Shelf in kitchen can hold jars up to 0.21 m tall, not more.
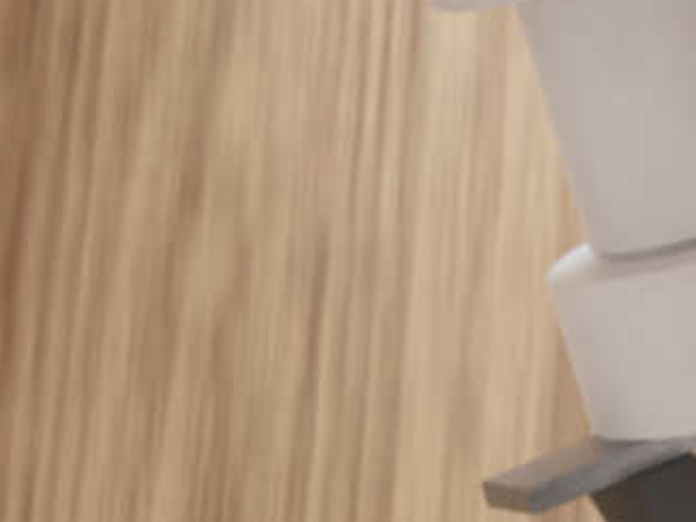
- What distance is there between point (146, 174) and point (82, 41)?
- roughly 0.05 m
